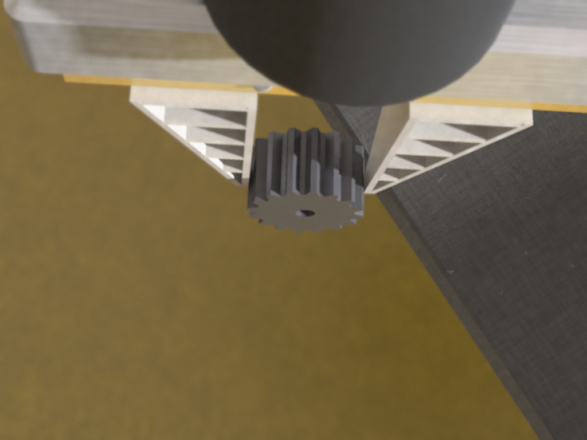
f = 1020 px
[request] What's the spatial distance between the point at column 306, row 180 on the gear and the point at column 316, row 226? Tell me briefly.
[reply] Approximately 0.028 m.
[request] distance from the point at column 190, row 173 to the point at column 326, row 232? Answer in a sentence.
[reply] I'd say 0.207 m.
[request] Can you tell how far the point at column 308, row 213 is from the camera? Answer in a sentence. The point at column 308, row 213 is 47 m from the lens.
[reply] I think there's been a mix-up: it looks like 0.315 m, not 47 m.
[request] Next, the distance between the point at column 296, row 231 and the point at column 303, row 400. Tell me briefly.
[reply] 1.068 m or so.
